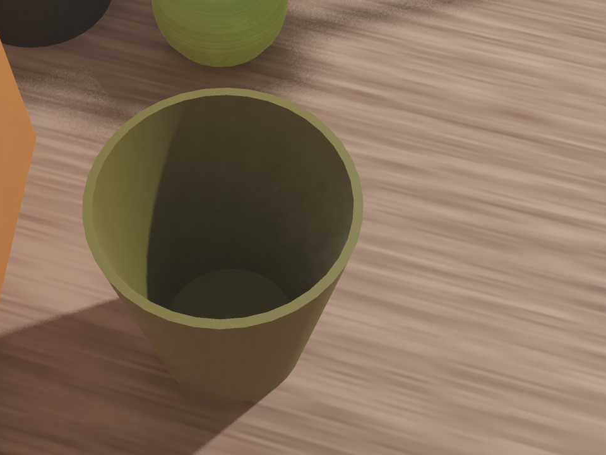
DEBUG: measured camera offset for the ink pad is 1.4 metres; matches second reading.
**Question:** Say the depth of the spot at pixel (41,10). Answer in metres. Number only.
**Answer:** 0.409

